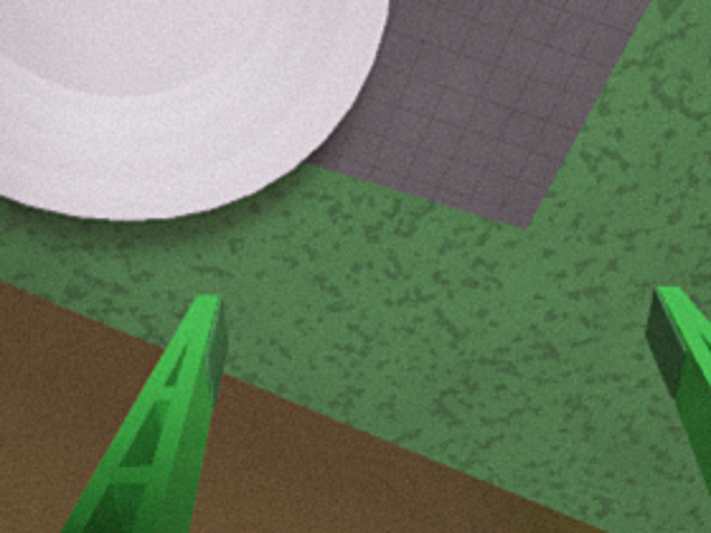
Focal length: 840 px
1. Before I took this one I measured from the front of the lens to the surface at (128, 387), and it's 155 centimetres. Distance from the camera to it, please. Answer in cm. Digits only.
155
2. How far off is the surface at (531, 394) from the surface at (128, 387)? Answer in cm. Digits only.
121.3
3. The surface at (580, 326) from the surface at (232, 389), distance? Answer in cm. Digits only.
118.4
